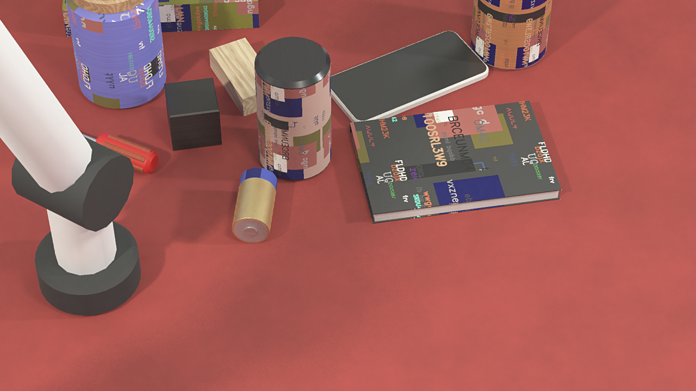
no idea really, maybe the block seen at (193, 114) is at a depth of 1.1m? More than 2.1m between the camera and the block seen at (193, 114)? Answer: No
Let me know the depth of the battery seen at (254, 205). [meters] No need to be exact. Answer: 1.5
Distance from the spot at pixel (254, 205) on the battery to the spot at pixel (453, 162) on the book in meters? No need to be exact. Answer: 0.2
